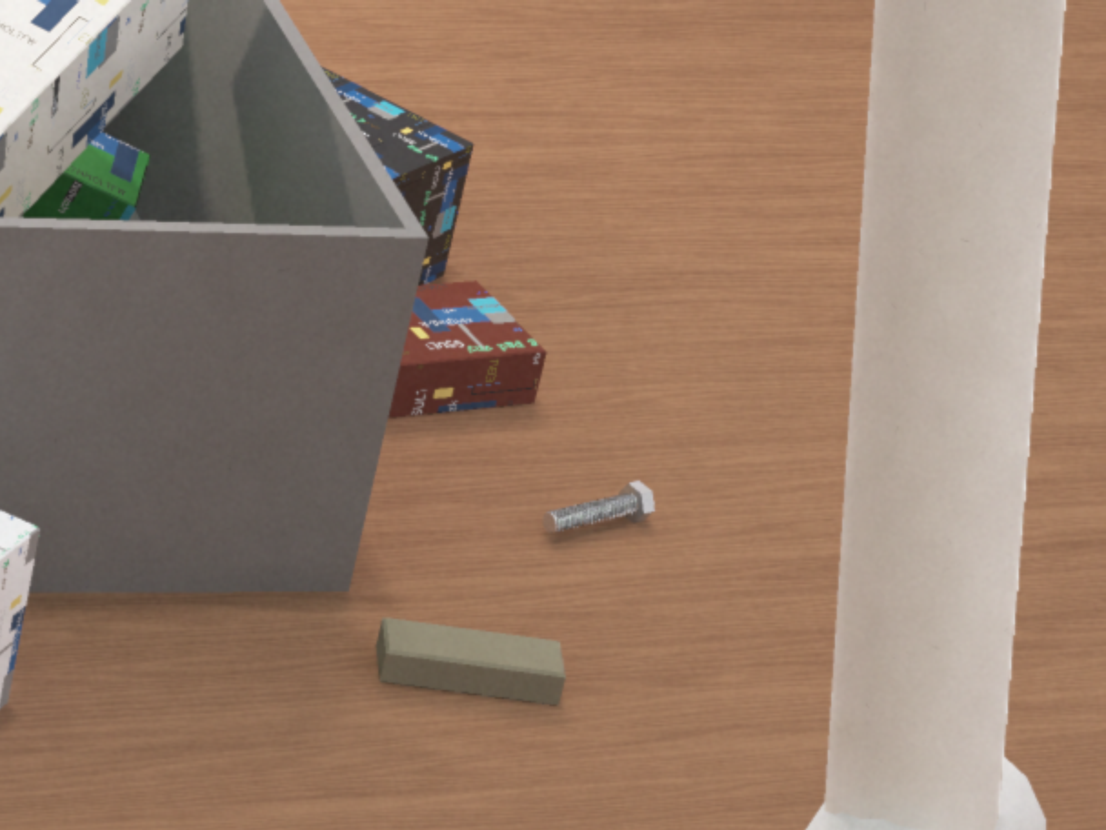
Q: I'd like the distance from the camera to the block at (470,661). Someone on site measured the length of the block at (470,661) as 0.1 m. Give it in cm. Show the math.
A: Actual size = 10.0 cm (given)
Edge pixels: (378, 649), (565, 674)
Size in the image = √((565 - 378)² + (674 - 649)²) = 189 px
Focal length ≈ 4500 px
Distance = focal length × actual size / size in the image = 4500 × 10.0 / 189 = 238.1 cm
